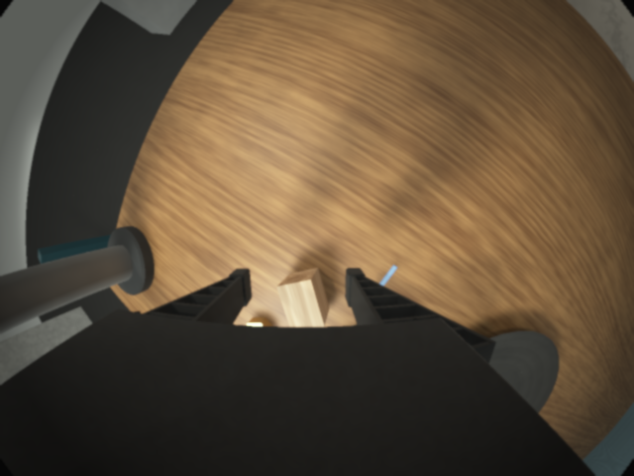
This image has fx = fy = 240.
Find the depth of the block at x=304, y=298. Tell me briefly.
The depth is 181 millimeters.
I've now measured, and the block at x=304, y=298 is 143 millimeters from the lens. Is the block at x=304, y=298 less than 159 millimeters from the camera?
yes
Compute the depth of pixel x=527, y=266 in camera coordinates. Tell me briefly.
140 millimeters from the camera.
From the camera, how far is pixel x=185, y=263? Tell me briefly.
That's 188 millimeters.
